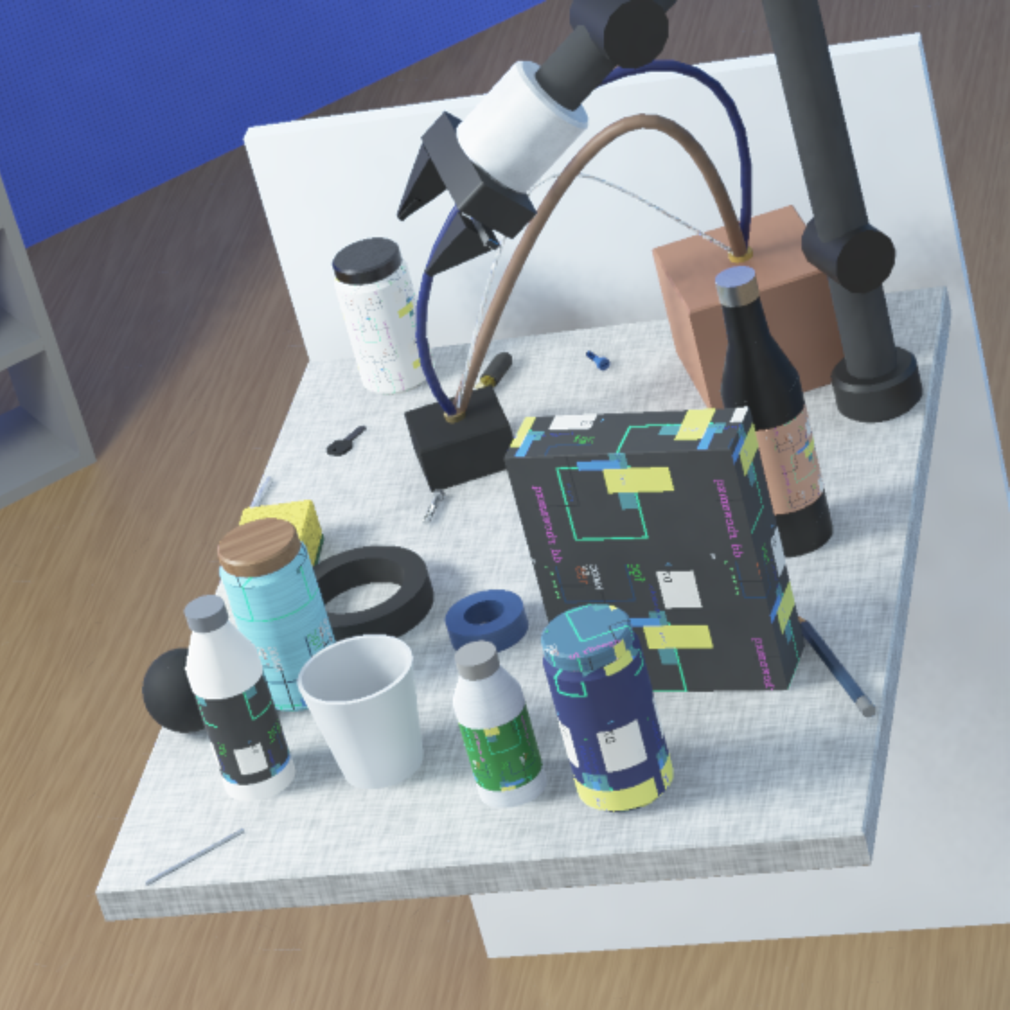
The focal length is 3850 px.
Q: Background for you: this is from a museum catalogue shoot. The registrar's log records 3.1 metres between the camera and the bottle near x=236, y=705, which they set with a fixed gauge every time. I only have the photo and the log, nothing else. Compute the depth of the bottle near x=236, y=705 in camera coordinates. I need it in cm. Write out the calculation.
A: Depth ≈ 310.0 cm, as given
So the depth is 310.0 cm.
